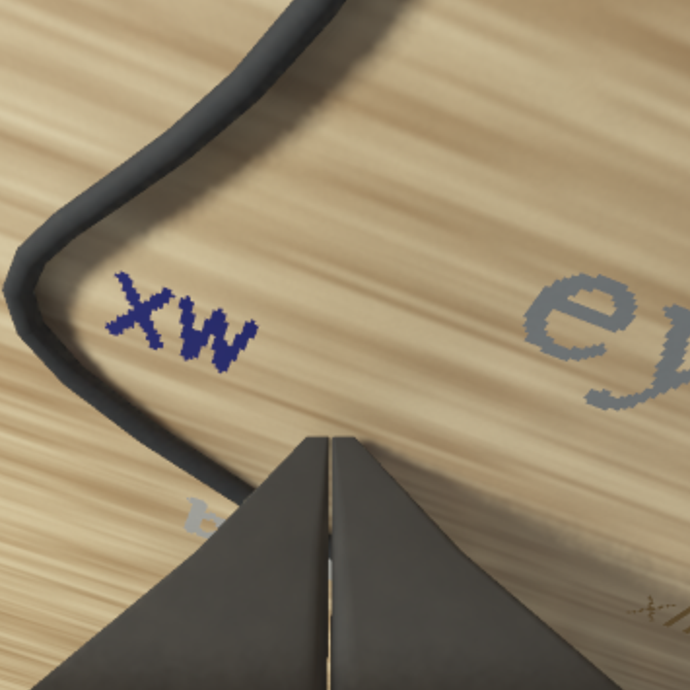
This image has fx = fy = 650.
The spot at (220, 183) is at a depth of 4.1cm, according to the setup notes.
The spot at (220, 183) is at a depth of 4.1cm.
